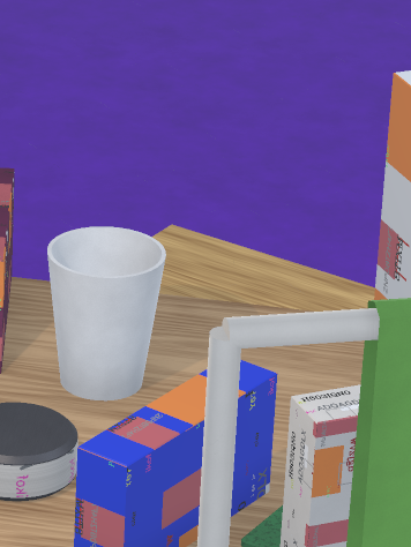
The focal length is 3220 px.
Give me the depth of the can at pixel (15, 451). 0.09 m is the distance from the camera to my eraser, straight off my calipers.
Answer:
I'd estimate 2.17 m.
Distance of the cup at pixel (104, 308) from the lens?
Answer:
2.27 m or so.
